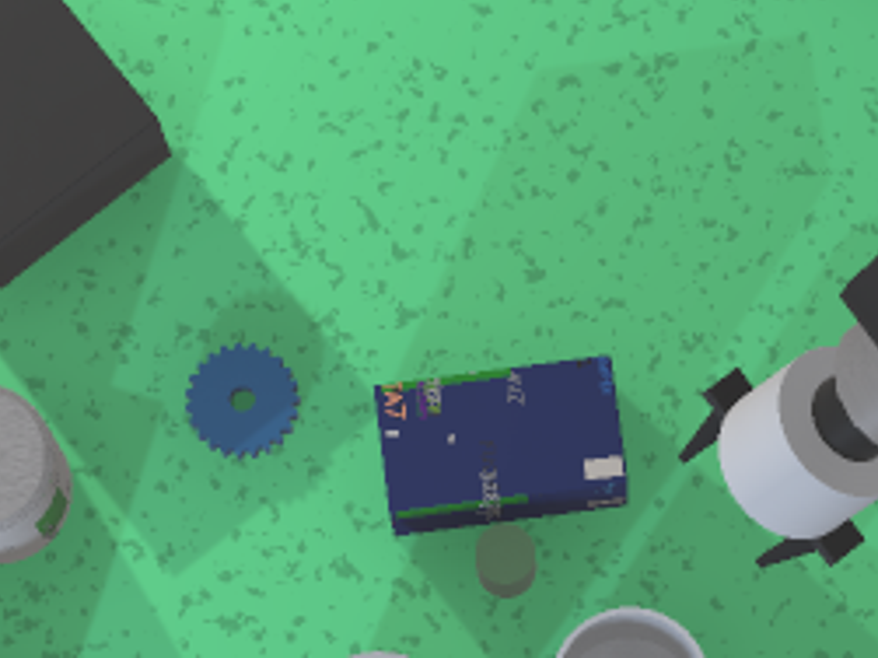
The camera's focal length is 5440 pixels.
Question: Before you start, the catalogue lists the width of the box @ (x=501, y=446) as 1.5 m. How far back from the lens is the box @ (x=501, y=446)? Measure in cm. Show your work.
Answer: 1.5 m can't be right, so I'll go by the picture.
Physical size ≈ 7.3 cm
Edges: (492, 373), (511, 519)
Size in the image = √((511 - 492)² + (519 - 373)²) = 147 px
Distance = focal length × physical size / size in the image = 5440 × 7.3 / 147 = 270.1 cm
